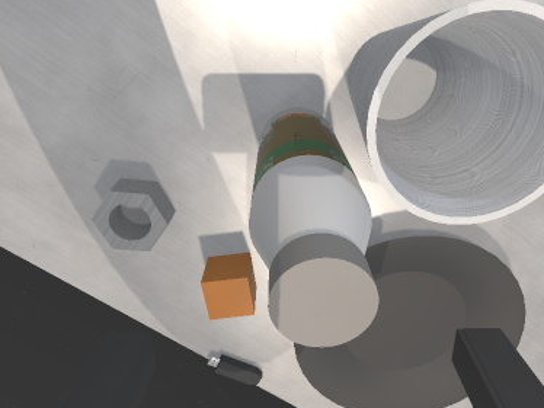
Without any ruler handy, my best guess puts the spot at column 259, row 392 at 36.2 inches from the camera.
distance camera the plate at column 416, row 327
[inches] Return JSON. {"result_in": 11.7}
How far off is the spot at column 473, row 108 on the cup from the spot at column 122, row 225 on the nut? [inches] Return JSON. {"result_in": 8.2}
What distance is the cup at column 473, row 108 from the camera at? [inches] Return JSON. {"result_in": 7.3}
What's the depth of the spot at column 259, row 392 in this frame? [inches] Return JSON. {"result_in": 32.1}
